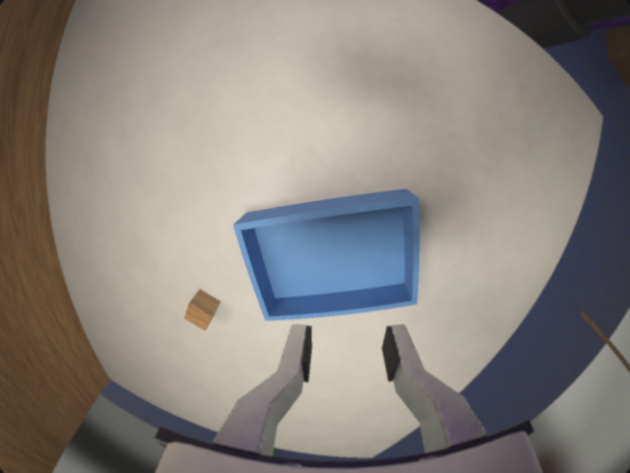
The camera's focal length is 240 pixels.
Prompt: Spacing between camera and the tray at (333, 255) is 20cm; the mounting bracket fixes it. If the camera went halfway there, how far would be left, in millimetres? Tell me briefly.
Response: That would be 100mm.

